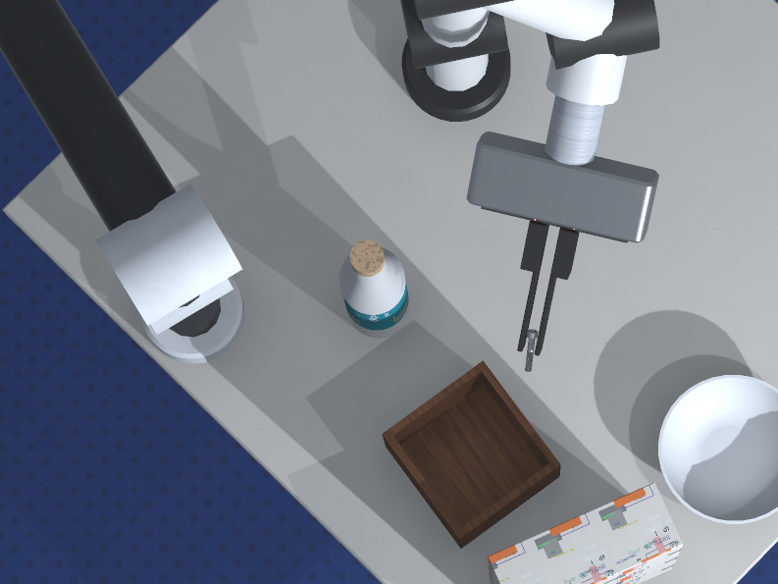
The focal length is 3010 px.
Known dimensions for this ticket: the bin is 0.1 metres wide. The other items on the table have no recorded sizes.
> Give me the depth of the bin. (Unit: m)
2.41 metres
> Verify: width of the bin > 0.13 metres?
no
